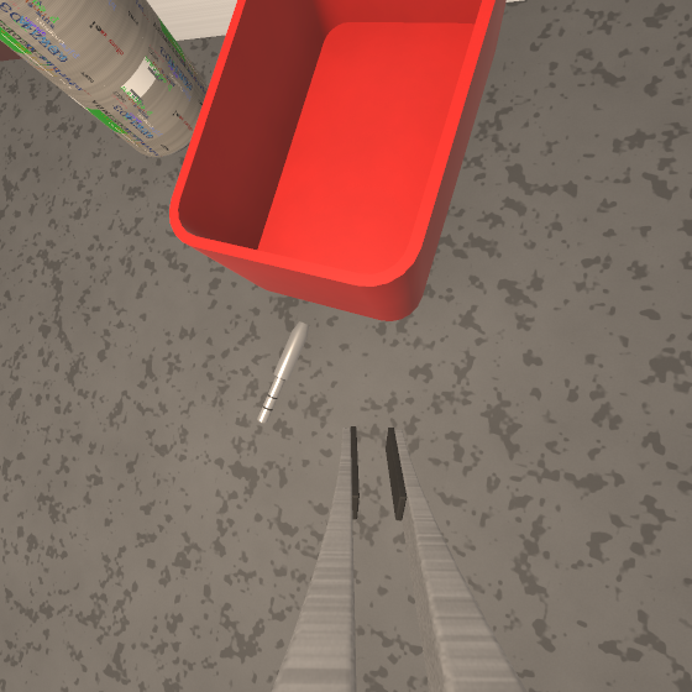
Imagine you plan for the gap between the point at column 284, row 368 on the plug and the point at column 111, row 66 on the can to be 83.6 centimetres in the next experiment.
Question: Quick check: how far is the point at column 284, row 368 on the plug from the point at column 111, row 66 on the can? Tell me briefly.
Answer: ~19.3 centimetres

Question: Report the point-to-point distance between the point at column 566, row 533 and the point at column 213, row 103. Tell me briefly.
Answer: Around 26.6 centimetres, point to point.

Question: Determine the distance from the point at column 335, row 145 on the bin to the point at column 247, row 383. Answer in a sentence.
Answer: The distance is about 16.4 centimetres.

